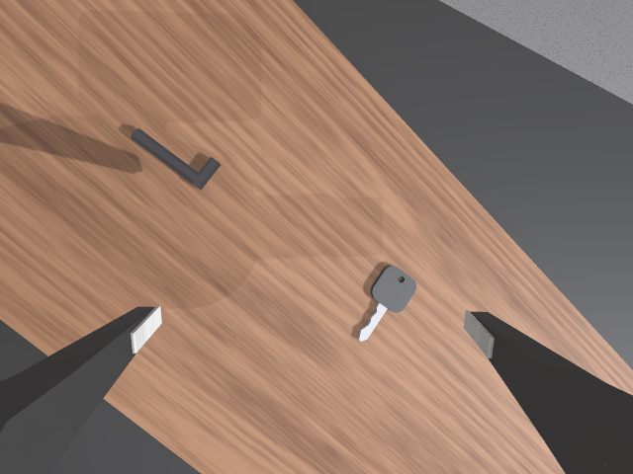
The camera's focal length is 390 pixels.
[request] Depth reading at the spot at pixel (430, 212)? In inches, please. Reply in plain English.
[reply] About 9.3 inches.
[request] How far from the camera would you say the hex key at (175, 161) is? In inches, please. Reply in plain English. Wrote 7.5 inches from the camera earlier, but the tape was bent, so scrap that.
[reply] About 7.9 inches from the camera.
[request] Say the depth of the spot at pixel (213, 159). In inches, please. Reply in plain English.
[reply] Estimated at 8 inches.
